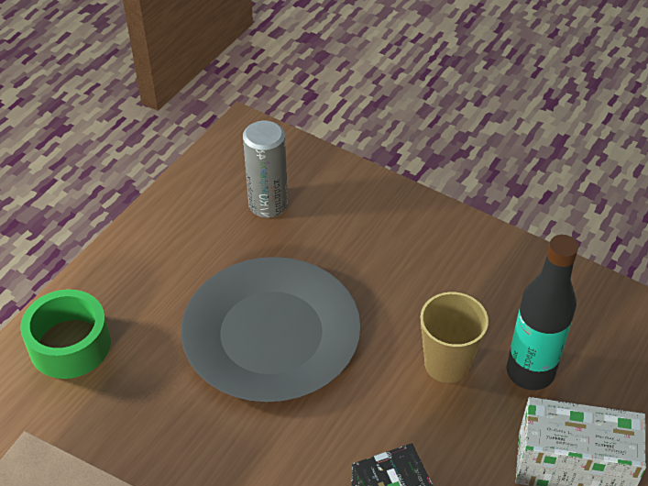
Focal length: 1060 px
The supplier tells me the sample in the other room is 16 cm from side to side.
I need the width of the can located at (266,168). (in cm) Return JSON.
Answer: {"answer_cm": 5}
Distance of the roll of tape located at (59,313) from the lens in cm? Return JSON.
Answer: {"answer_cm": 130}
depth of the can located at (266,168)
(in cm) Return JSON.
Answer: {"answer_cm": 135}
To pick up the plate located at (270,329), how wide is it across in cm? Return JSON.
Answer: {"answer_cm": 22}
